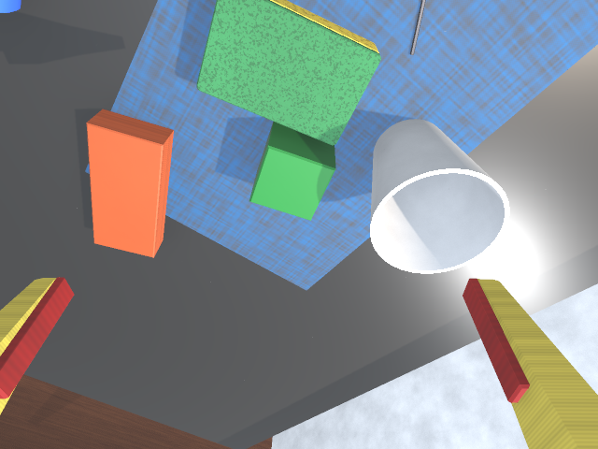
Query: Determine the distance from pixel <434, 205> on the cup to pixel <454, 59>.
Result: 11.4cm
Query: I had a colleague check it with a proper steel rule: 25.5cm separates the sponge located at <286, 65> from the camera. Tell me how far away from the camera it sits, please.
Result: 25.5cm
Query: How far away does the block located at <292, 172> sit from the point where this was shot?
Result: 28.5cm
